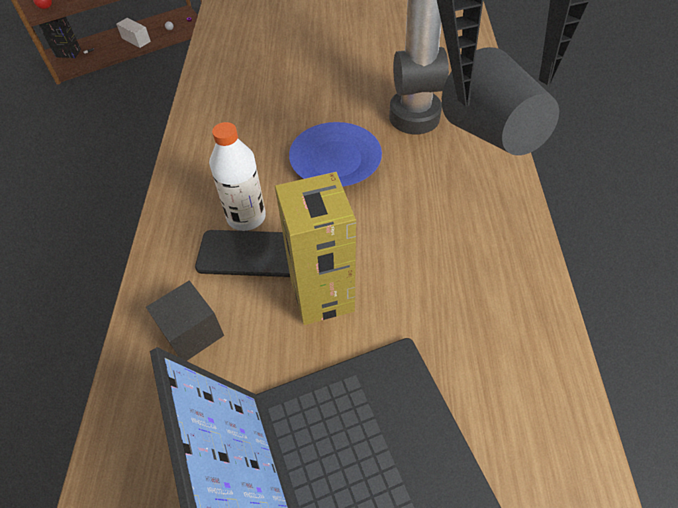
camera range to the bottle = 687 millimeters.
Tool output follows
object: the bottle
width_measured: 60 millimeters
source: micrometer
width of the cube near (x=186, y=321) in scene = 62 millimeters.
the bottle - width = 60 millimeters.
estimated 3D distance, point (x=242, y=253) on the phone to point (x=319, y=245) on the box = 228 millimeters.
